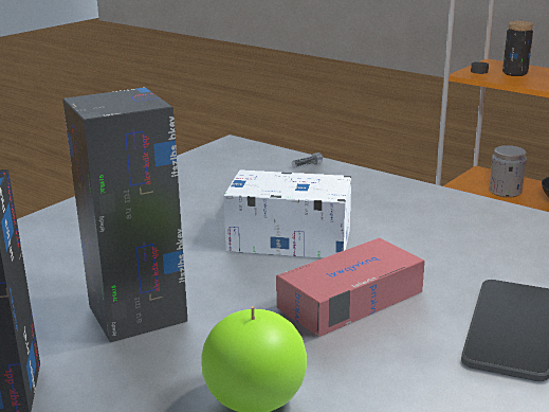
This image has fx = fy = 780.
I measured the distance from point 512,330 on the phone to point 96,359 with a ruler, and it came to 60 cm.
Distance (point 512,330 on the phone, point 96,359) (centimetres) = 60
